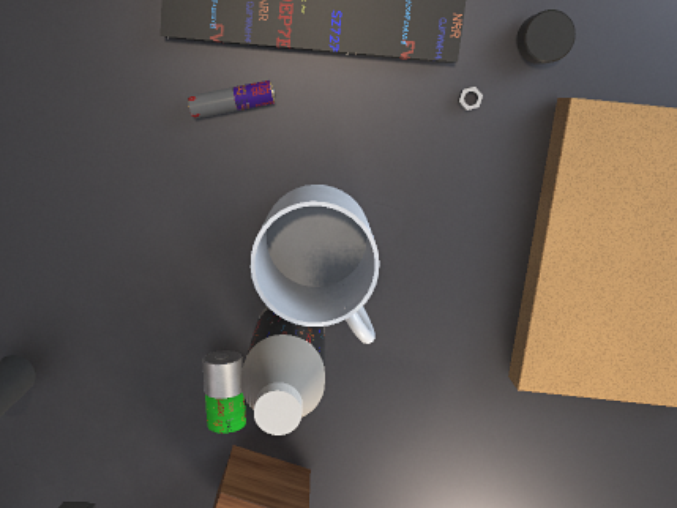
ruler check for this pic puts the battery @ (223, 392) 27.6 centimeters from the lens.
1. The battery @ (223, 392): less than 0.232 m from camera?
nope
